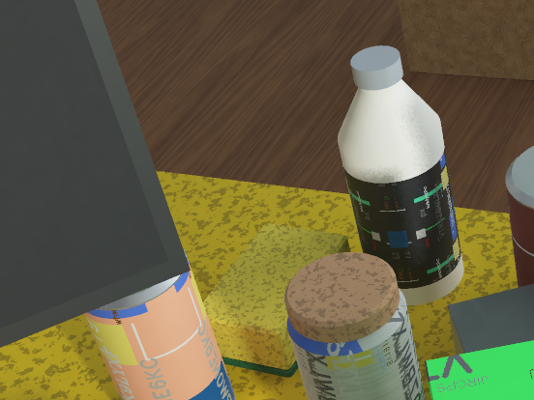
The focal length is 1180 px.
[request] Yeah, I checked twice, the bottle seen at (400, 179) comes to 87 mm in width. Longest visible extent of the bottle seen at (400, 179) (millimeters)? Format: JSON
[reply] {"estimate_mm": 241}
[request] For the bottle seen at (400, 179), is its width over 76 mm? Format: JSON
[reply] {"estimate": true}
